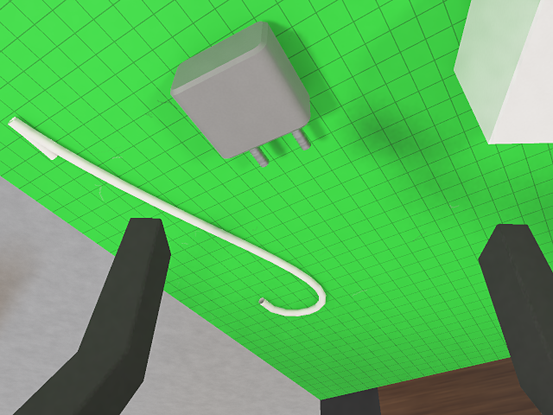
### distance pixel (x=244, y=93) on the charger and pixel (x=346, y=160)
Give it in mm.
Just about 66 millimeters.

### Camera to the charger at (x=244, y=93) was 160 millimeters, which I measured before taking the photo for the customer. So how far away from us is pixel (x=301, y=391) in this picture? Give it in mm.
The camera is 2528 millimeters from pixel (x=301, y=391).

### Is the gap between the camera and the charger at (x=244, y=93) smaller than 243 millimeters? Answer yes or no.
Yes.

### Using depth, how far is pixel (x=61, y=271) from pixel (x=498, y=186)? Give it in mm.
1802 millimeters

